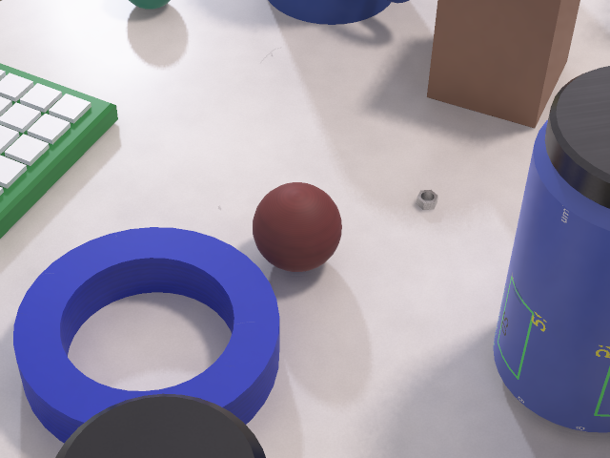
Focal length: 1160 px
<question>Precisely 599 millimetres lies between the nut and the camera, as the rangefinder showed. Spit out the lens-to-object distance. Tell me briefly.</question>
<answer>599 millimetres from the camera.</answer>
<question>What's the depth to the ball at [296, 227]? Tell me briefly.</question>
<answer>533 millimetres from the camera.</answer>
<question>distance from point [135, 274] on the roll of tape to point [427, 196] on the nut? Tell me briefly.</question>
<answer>Straight line: 158 millimetres.</answer>
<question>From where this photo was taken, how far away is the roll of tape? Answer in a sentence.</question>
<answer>The camera is 542 millimetres from the roll of tape.</answer>
